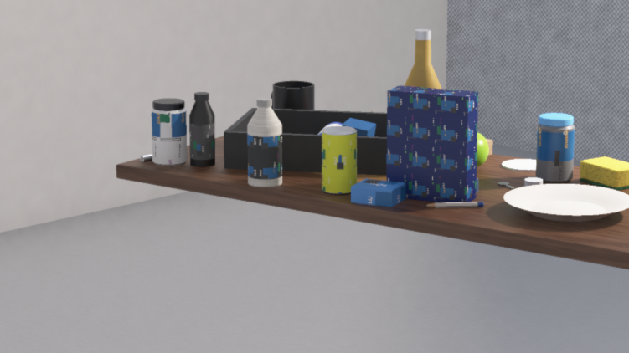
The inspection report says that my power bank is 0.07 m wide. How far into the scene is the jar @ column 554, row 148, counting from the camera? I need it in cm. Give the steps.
Real size ~ 7.1 cm
Opposite edges: (536, 147), (573, 148)
Size in the image = sqrt((573 - 536)**2 + (148 - 147)**2) = 37 px
Focal length ~ 1720 px
Distance = focal length * real size / size in the image = 1720 * 7.1 / 37 = 330.1 cm
